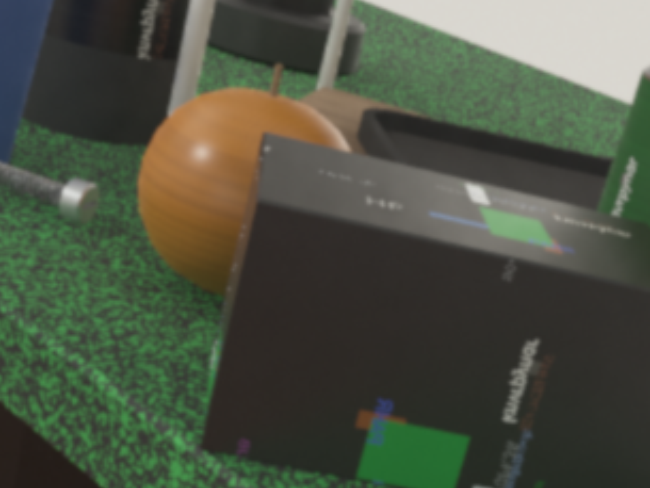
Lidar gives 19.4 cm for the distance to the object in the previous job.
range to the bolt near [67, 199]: 48.1 cm
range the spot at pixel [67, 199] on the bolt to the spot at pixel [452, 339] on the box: 19.6 cm
